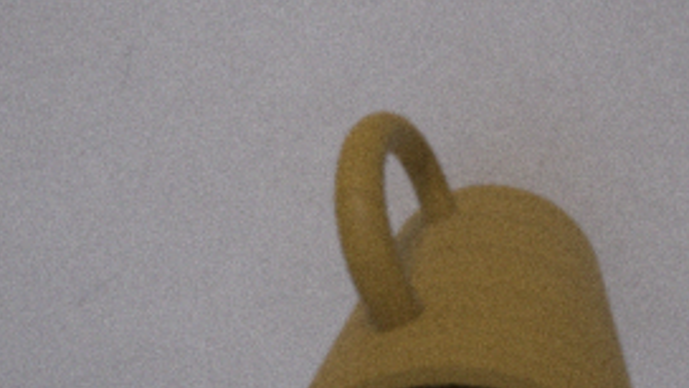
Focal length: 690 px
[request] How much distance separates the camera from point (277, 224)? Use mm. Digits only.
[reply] 240
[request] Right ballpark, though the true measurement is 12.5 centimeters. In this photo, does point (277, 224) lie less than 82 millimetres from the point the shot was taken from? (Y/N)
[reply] N.
